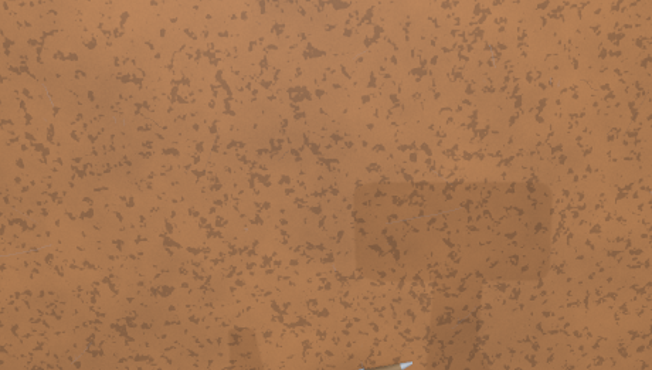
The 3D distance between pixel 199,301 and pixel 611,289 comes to 19.4 cm.
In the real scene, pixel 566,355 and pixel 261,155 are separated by 17.5 cm, point to point.
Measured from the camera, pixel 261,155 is 22.9 cm away.
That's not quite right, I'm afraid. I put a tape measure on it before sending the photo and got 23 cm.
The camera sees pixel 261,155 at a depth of 23 cm.
